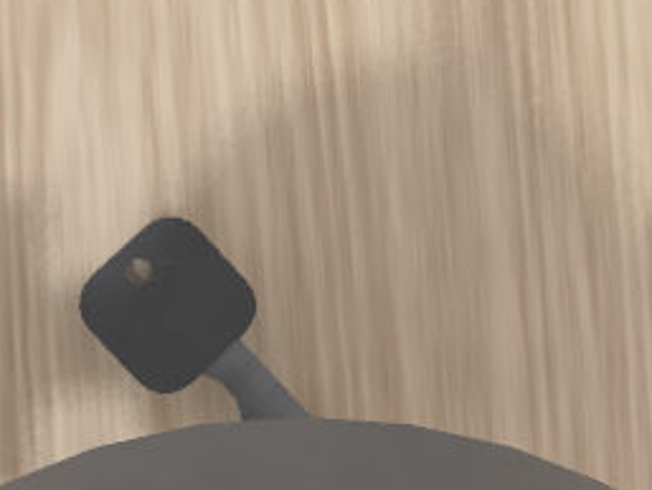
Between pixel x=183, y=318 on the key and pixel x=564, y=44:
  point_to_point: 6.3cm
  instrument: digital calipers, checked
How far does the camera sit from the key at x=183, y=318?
about 12.8cm
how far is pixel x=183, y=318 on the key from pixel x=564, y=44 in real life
6.3cm
